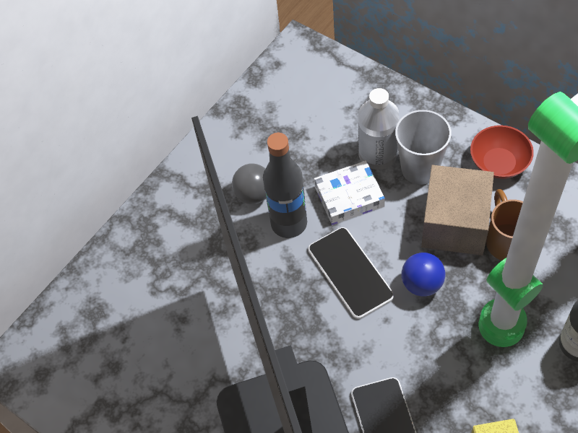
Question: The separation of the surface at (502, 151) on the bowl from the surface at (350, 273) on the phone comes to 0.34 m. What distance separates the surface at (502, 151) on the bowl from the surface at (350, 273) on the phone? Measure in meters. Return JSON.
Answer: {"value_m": 0.34}

